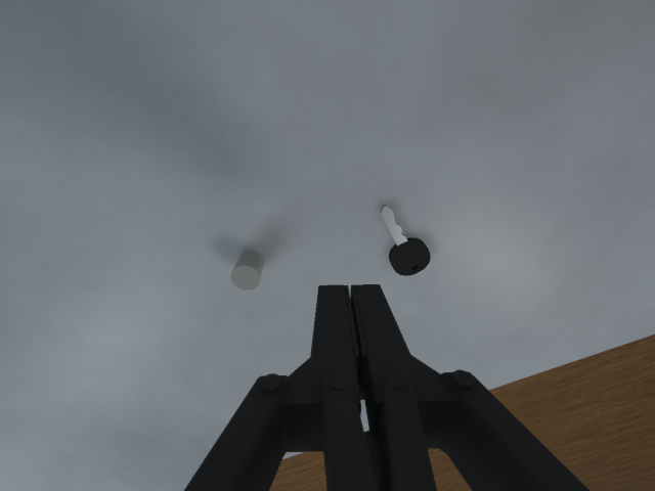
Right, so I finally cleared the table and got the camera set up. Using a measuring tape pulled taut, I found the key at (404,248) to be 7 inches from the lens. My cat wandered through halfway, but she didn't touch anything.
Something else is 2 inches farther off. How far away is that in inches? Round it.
It works out to 9 inches.
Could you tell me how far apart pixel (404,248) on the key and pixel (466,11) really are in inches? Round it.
Straight line: 5 inches.
